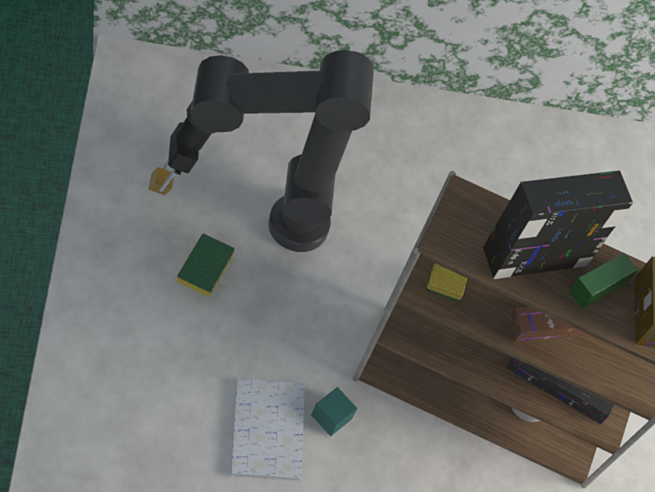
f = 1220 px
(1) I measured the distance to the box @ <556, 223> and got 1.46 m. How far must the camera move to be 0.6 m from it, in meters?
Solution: 0.86
